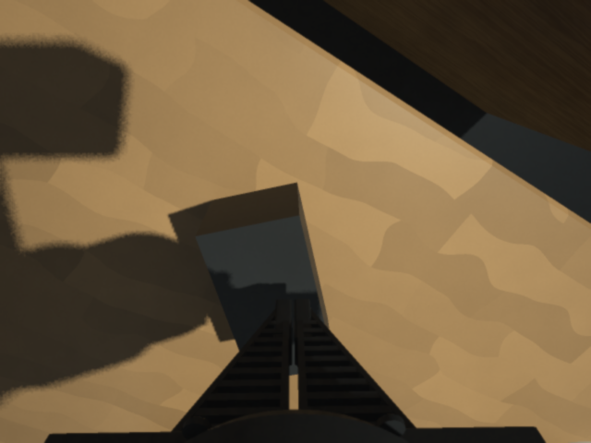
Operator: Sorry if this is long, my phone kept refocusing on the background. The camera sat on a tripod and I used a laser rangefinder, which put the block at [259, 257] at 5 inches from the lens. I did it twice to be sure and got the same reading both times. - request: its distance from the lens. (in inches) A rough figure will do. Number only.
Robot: 5
